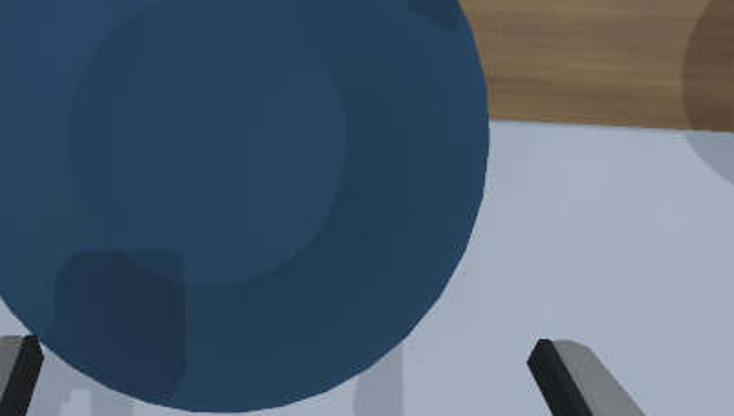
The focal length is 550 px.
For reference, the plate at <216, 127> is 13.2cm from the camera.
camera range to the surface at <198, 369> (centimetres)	13.4
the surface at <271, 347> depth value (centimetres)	13.4
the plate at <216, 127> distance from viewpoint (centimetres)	13.2
